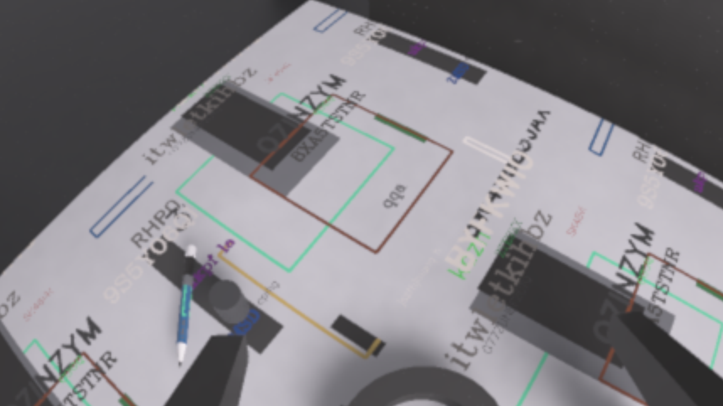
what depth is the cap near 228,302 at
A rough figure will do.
34cm
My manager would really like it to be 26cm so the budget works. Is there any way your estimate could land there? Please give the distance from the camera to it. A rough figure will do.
34cm
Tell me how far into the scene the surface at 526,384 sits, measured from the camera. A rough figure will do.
32cm
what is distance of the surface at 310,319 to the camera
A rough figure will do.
36cm
